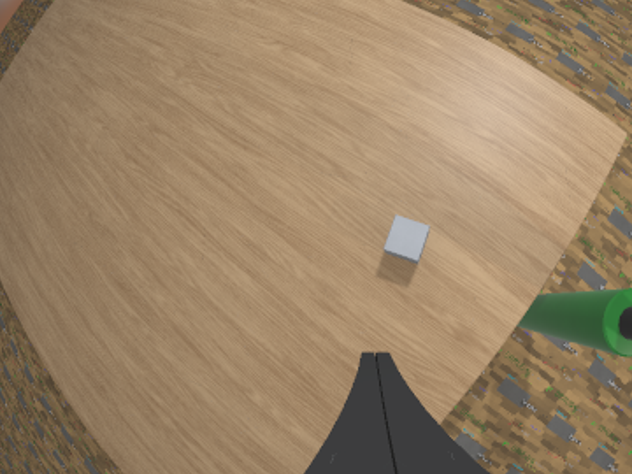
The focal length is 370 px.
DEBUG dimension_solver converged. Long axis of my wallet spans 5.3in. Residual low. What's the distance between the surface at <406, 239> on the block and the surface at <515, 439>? 34.9in
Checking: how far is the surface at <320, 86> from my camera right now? 21in
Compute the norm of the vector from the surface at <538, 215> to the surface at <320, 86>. 14.1in
